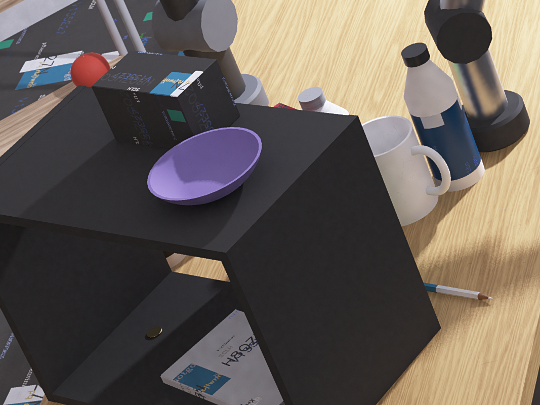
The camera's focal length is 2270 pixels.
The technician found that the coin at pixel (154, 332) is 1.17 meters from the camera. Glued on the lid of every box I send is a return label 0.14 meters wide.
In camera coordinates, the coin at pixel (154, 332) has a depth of 1.17 meters.
